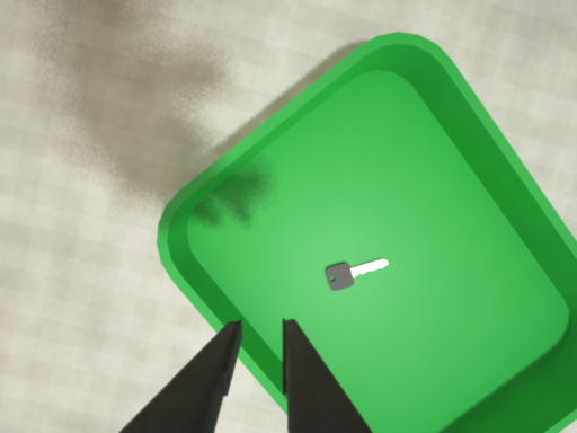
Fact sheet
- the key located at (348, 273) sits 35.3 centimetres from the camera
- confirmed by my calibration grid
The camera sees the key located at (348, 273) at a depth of 35.3 centimetres.
